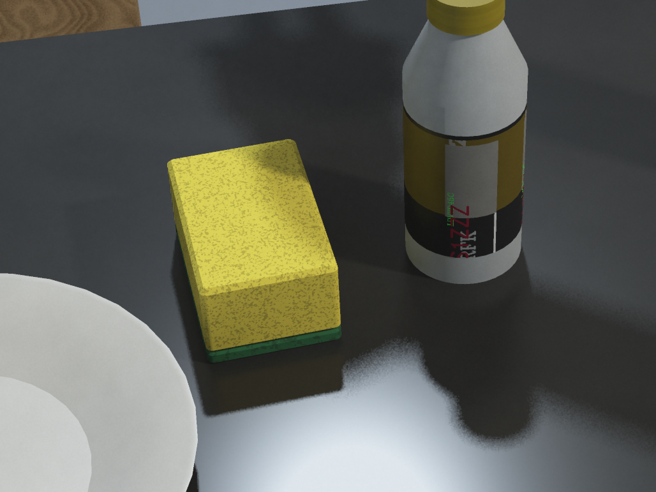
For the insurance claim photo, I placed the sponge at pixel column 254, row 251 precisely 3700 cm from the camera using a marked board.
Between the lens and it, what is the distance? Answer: I think there's been a mix-up: it looks like 71 cm, not 3700 cm.
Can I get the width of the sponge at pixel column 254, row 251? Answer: 5.9 cm
